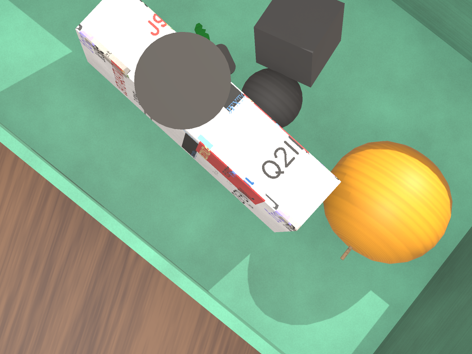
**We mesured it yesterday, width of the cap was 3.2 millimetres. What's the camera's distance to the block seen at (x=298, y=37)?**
About 510 millimetres.

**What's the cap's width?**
It looks closer to 55 millimetres, so I'd double-check that 3.2 millimetres.

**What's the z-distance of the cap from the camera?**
About 462 millimetres.

